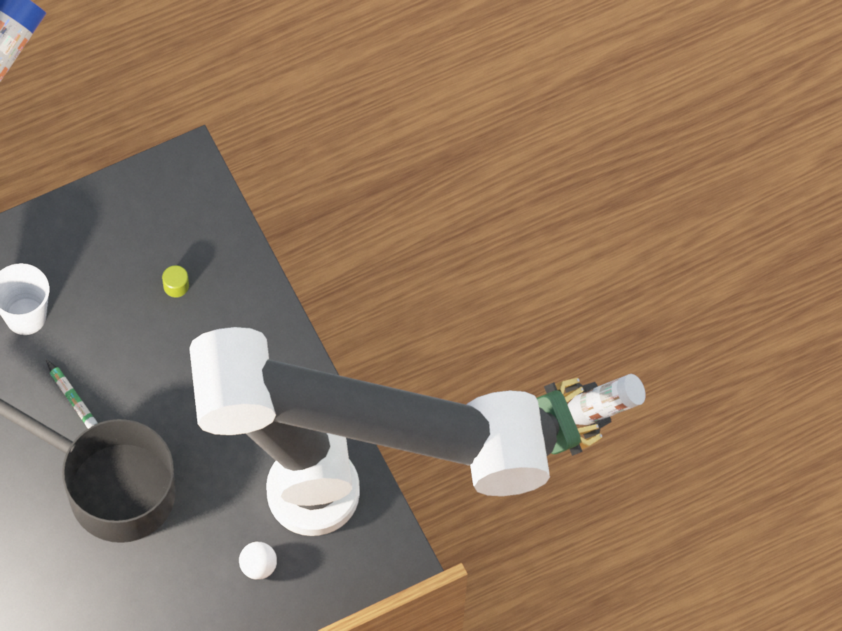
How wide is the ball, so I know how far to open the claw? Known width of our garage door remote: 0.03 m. roughly 0.05 m
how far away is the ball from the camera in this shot 4.7 m, roughly.
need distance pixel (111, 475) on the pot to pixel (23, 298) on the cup Around 0.34 m.
